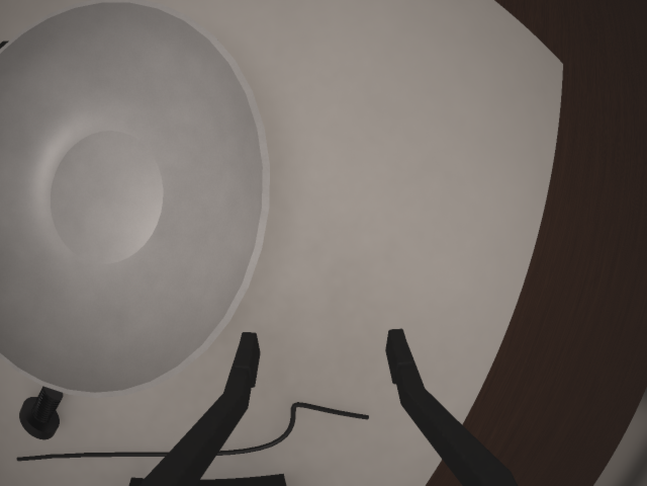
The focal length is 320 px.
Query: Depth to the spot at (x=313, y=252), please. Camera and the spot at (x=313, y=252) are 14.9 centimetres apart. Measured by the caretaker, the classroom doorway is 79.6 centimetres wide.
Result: 14.9 centimetres.
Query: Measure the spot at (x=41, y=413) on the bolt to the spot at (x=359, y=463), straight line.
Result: 18.6 centimetres.
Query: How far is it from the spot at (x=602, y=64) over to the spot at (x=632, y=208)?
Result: 74.5 centimetres.
